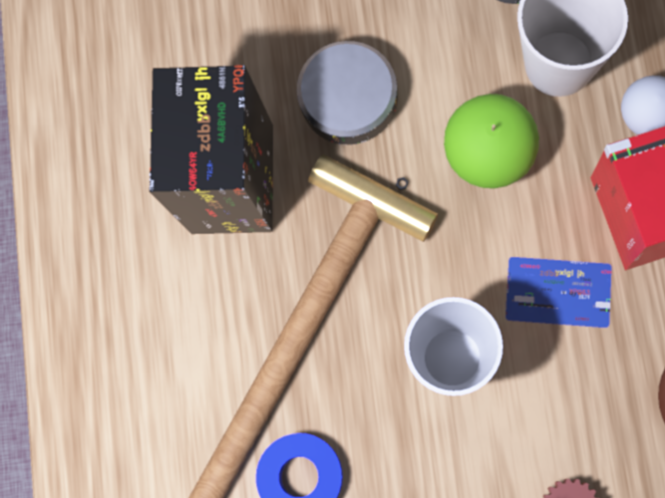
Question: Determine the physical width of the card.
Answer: 53 millimetres.

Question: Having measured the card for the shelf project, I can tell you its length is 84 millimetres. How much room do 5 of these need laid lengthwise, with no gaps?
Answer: 420 millimetres.

